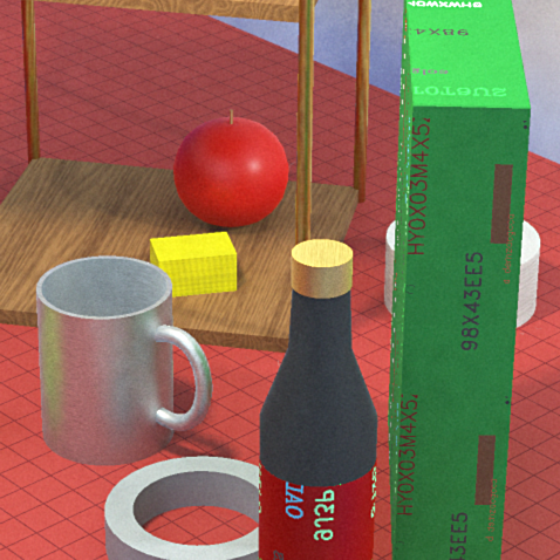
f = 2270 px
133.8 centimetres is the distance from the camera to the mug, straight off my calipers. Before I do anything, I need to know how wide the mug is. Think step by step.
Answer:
Distance from the camera = 133.8 cm, as given
Opposite edges: (40, 364), (205, 356)
Size in the image = sqrt((205 - 40)**2 + (364 - 356)**2) = 165 px
Real size = distance from the camera * size in the image / focal length = 133.8 * 165 / 2270 = 9.7 cm
